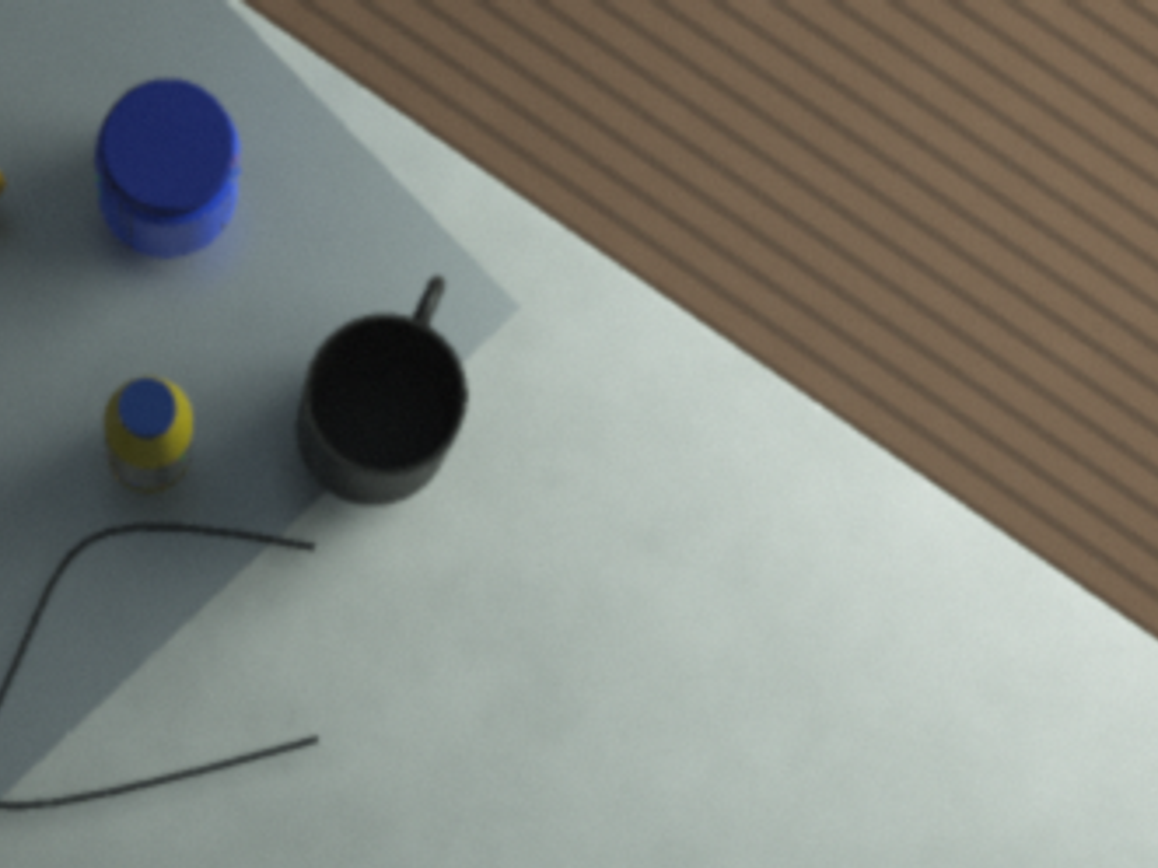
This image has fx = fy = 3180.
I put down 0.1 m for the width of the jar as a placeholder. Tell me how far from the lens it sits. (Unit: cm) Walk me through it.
True span ≈ 7.5 cm
Opposite edges: (96, 168), (236, 168)
Span in pixels = 236 − 96 = 140 px
Distance from the camera = focal length × true span / span in pixels = 3180 × 7.5 / 140 = 170.4 cm
